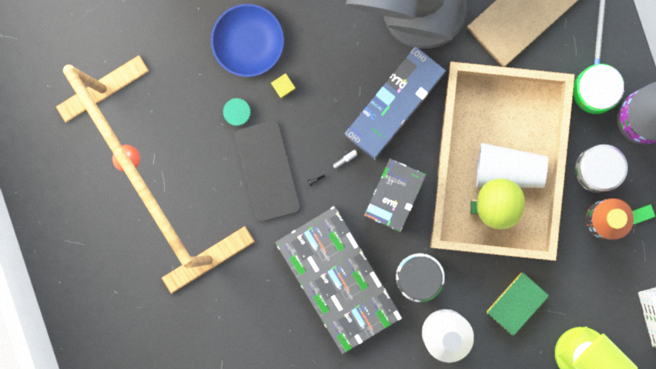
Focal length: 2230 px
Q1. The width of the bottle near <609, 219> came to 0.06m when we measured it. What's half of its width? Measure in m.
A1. It works out to 0.03m.

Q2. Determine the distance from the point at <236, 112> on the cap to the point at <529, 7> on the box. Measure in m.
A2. I get 0.48m.

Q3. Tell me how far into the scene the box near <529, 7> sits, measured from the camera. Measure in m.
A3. Depth: 3.45m.

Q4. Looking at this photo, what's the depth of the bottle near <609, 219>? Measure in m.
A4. 3.29m from the camera.

